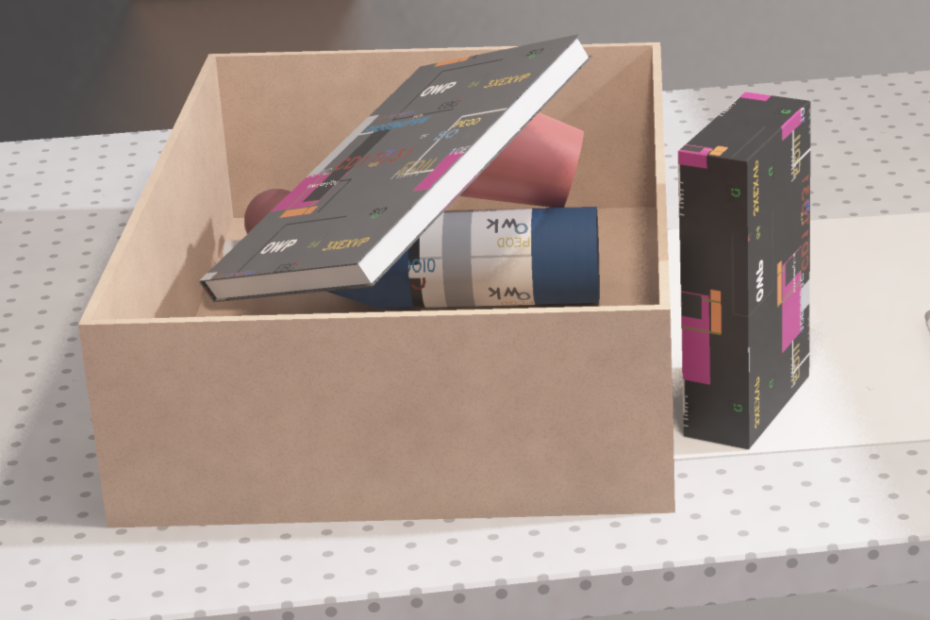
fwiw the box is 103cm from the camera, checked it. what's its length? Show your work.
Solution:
Depth = 103.0 cm (from the question)
Edges: (742, 447), (744, 92)
Size in pixels = sqrt((744 - 742)**2 + (447 - 92)**2) = 355 px
Focal length ~ 2300 px
Real size = depth * size in pixels / focal length = 103.0 * 355 / 2300 = 15.9 cm
